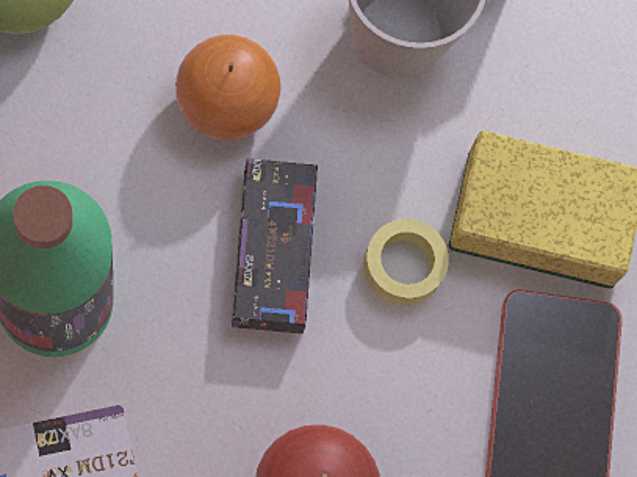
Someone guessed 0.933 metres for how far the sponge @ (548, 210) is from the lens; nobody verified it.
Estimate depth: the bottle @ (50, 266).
roughly 1.033 metres
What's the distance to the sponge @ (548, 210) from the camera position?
roughly 1.165 metres
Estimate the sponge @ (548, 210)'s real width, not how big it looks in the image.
roughly 0.072 metres
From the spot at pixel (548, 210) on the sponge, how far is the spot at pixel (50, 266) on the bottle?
roughly 0.312 metres
